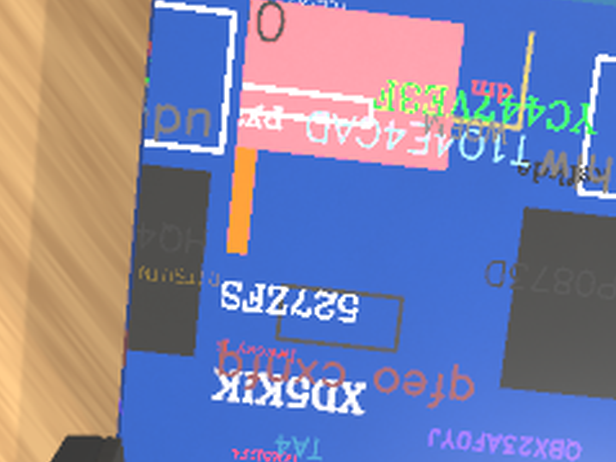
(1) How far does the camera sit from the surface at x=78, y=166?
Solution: Approximately 242 millimetres.
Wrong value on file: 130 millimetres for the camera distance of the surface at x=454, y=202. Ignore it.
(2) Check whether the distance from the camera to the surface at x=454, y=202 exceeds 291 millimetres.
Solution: no
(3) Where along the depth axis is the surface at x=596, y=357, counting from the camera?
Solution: It's roughly 190 millimetres from the lens.
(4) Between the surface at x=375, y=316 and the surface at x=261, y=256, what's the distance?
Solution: Roughly 23 millimetres.
